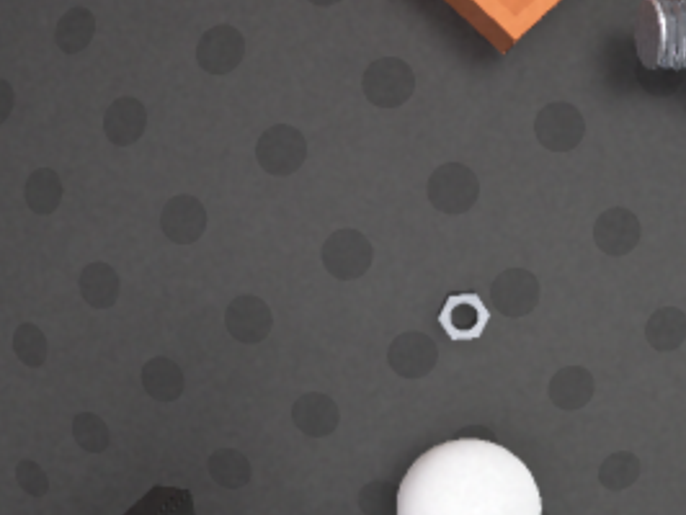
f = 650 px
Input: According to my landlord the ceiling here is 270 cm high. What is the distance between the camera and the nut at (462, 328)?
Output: The nut at (462, 328) sits 23.1 cm from the camera.
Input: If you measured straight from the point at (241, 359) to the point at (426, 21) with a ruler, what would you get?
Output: Between the point at (241, 359) and the point at (426, 21), the distance is 14.3 cm.
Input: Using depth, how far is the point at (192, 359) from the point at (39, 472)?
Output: Going straight from the point at (192, 359) to the point at (39, 472) covers 10 cm.
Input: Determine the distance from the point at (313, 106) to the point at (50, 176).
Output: Between the point at (313, 106) and the point at (50, 176), the distance is 11 cm.
